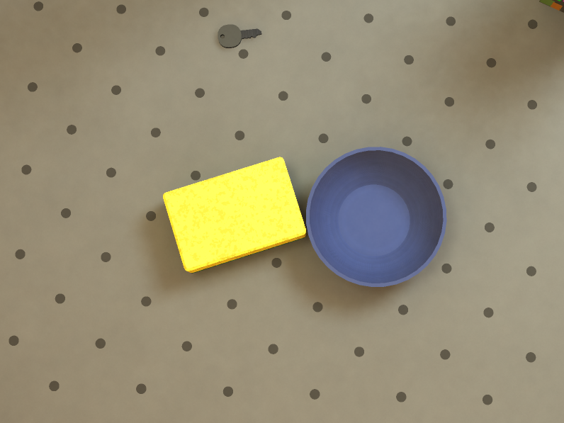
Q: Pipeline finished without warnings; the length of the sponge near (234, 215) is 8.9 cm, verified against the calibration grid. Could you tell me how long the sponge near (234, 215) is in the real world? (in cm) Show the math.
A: Real size ~ 8.9 cm (your figure)
There's nothing to calculate: the length is 8.9 cm.
